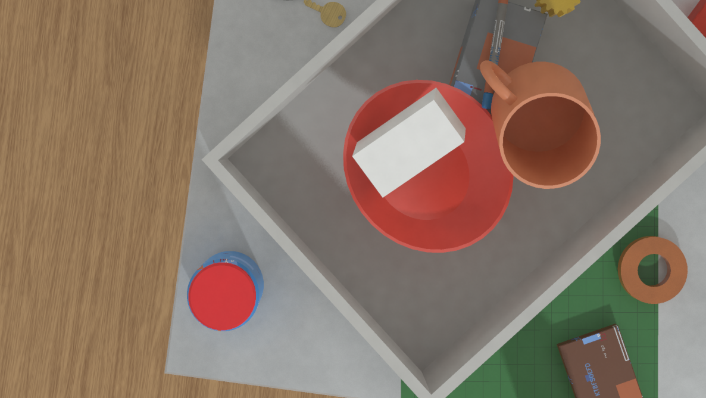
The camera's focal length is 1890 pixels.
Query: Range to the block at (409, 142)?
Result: 5.4 feet
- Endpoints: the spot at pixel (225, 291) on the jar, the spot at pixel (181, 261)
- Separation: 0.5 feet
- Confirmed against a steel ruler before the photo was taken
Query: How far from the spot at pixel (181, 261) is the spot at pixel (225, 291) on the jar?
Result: 0.5 feet
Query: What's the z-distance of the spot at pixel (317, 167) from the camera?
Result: 5.7 feet
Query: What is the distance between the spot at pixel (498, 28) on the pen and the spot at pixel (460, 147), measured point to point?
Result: 0.4 feet
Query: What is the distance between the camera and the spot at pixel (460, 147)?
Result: 5.5 feet
